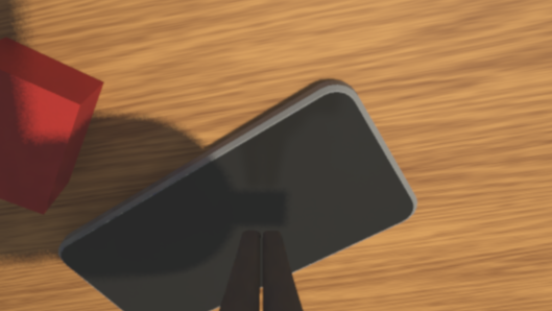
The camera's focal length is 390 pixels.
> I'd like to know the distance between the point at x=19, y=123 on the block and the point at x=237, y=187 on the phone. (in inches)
3.1 inches
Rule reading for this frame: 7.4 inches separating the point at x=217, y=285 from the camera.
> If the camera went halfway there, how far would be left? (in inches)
3.7 inches
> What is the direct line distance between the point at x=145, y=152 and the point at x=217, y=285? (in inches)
2.9 inches
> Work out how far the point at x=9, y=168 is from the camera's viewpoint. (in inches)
5.4 inches
